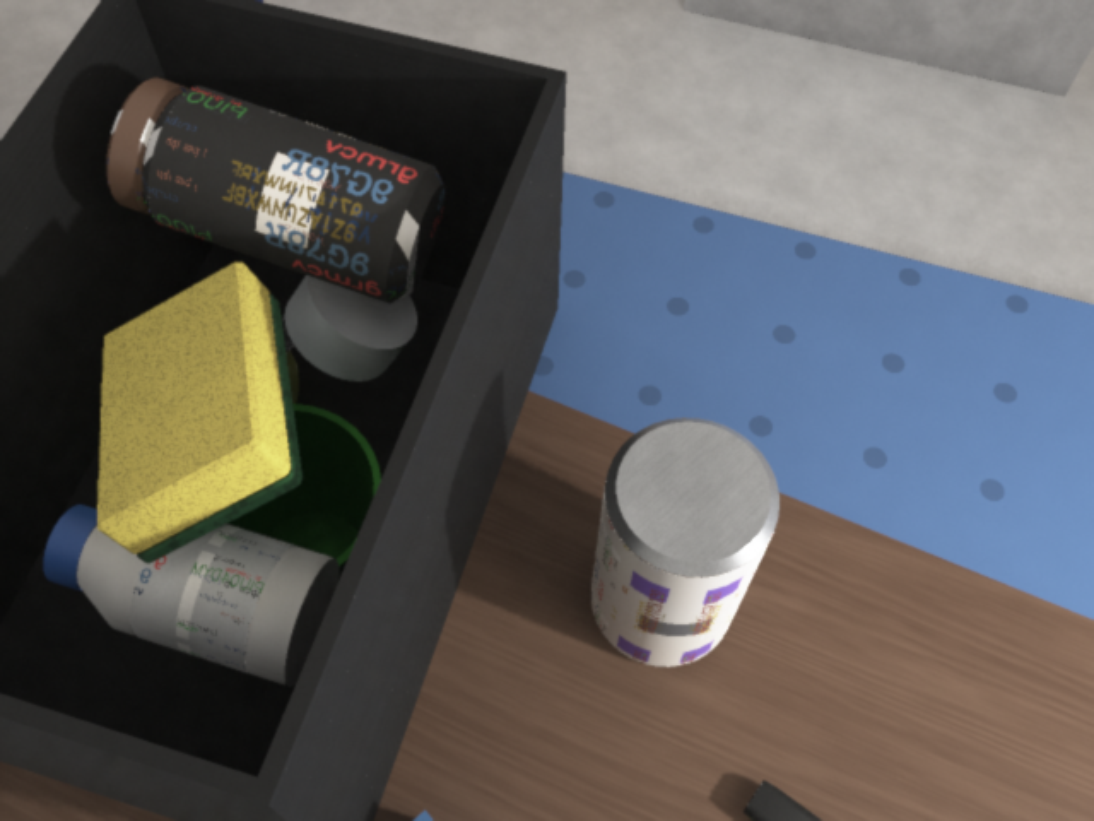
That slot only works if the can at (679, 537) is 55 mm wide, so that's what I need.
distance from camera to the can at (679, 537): 411 mm.
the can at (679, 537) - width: 62 mm.
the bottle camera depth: 390 mm.
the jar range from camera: 440 mm.
